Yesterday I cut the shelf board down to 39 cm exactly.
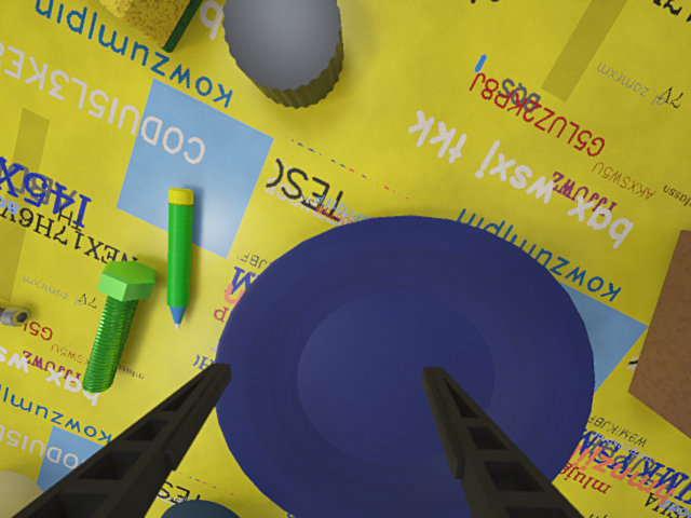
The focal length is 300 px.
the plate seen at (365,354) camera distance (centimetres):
19
